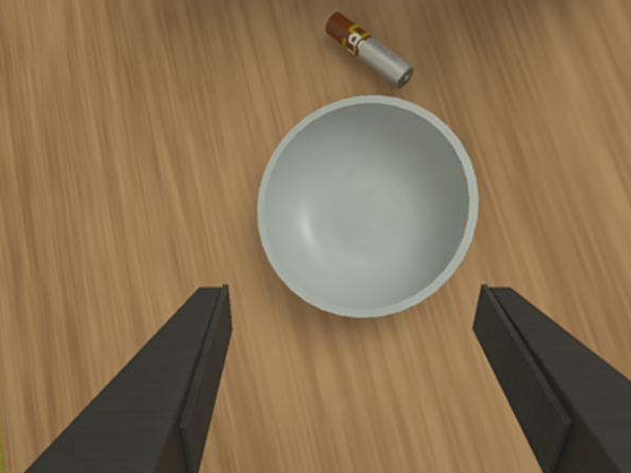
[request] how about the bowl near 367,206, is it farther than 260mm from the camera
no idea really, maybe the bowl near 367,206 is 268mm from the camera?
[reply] no
